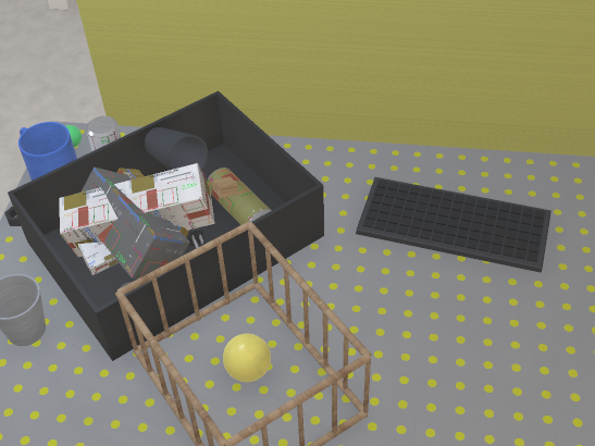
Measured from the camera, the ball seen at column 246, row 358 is 1185mm away.
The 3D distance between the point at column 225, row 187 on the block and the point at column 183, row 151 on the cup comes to 112mm.
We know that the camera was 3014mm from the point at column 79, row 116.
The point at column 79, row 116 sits 3014mm from the camera.
